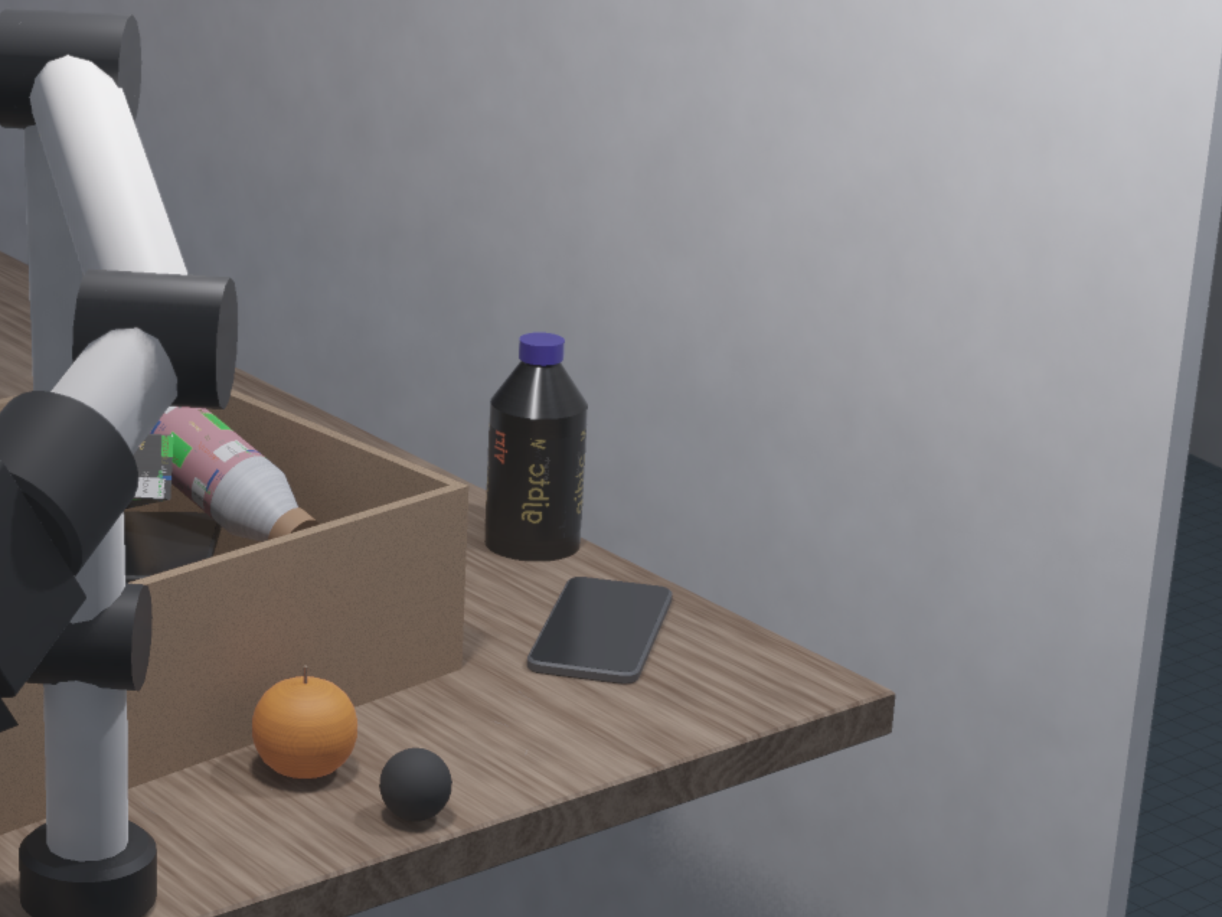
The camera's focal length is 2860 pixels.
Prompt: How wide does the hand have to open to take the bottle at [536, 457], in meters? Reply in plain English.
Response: Around 0.06 m across.

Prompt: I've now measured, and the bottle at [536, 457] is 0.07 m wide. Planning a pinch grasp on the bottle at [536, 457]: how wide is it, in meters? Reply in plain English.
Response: From what you told me, 0.07 m.

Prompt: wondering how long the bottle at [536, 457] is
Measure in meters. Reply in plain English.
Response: 0.17 m end to end.

